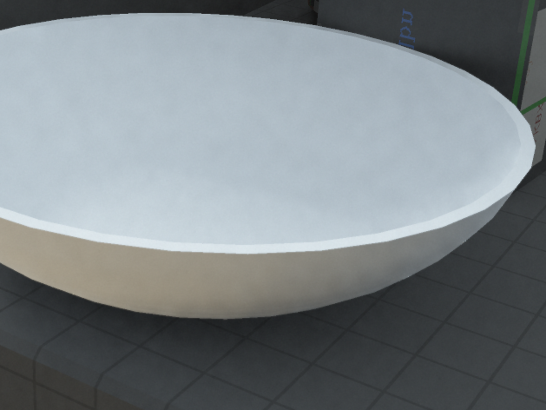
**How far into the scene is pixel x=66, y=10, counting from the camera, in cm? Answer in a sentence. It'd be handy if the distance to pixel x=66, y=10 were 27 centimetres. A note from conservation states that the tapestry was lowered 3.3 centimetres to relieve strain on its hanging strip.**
It's about 31.6 centimetres away.

